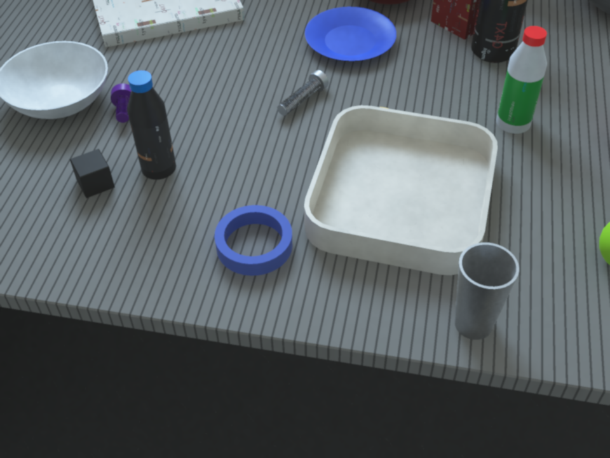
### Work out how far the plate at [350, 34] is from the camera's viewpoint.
52.7 in

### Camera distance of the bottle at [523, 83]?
43.5 in

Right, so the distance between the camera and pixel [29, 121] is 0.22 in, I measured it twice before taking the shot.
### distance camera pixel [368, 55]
50.6 in

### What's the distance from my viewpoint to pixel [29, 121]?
Roughly 47.5 in. The 0.22 in figure must have the wrong number or unit.

